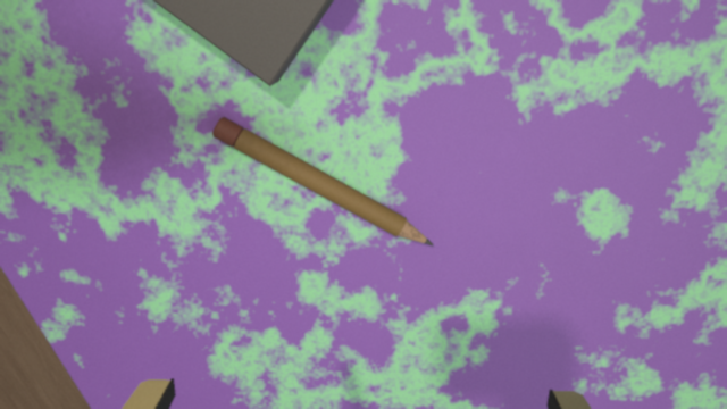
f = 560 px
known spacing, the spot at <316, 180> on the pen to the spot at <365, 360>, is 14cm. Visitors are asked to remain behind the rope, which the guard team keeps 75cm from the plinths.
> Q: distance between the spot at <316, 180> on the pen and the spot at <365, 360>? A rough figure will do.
14cm
